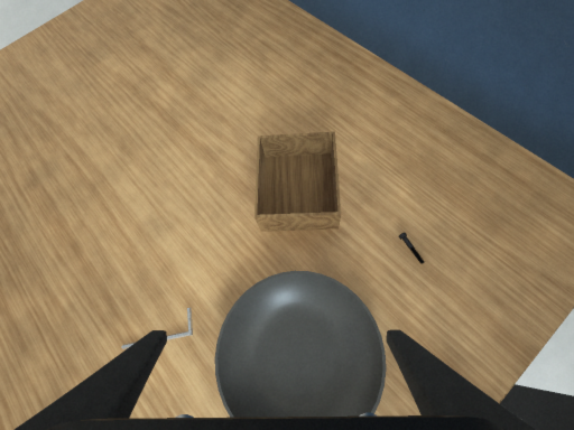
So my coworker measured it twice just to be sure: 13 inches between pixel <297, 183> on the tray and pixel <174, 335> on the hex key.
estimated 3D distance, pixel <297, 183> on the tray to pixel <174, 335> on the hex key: 13 inches.
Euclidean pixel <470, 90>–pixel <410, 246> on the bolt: 20 inches.
